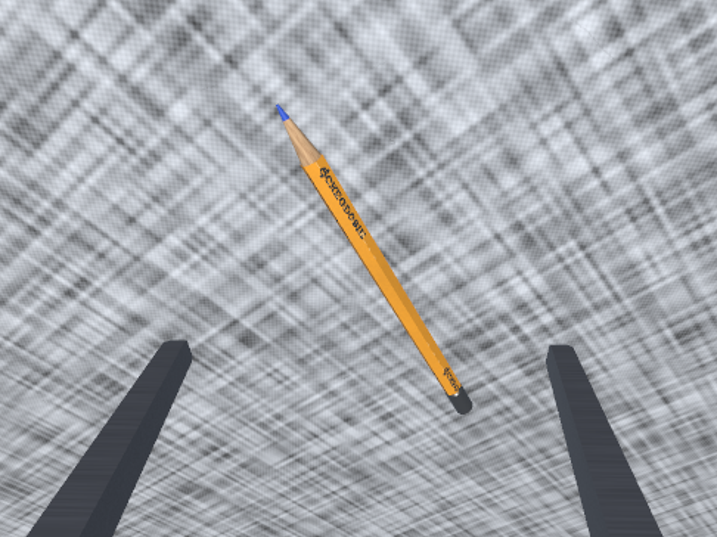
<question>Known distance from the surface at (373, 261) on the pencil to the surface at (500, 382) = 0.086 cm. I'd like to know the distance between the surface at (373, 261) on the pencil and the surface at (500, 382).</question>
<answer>It looks closer to 0.086 metres, so I'd double-check that 0.086 cm.</answer>
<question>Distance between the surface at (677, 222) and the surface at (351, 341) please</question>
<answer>0.123 metres</answer>
